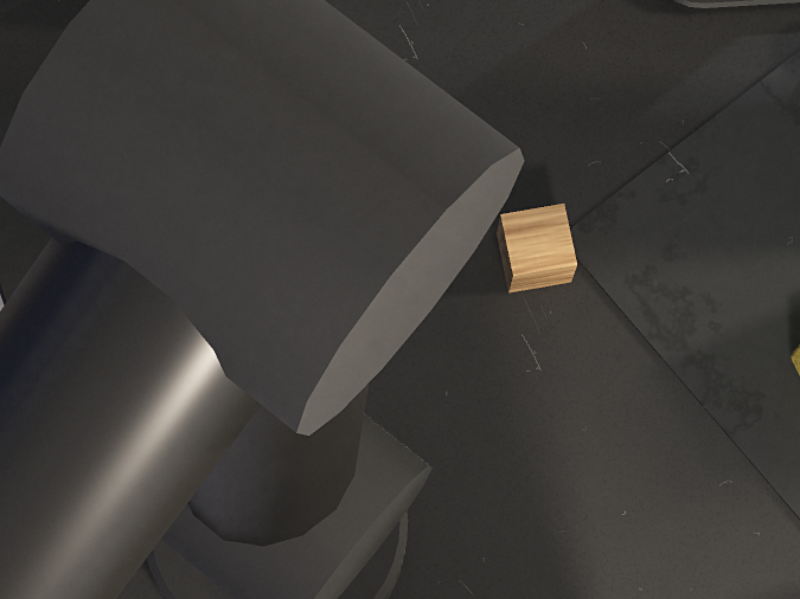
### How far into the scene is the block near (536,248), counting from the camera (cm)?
112.5 cm.

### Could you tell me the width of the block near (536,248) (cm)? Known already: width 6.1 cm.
6.1 cm.

